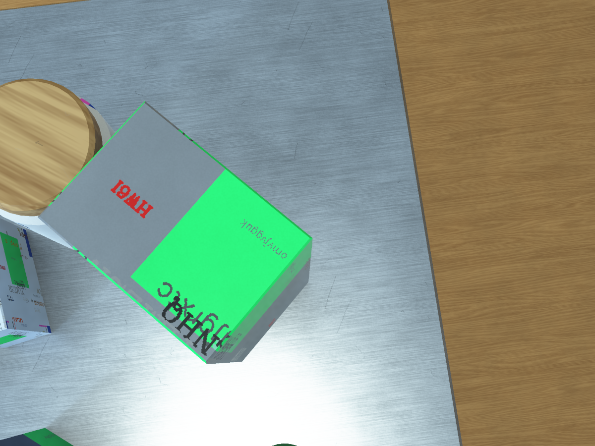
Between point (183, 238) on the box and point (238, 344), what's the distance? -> 7 centimeters
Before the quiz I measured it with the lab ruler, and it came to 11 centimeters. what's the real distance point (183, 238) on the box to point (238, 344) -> 11 centimeters
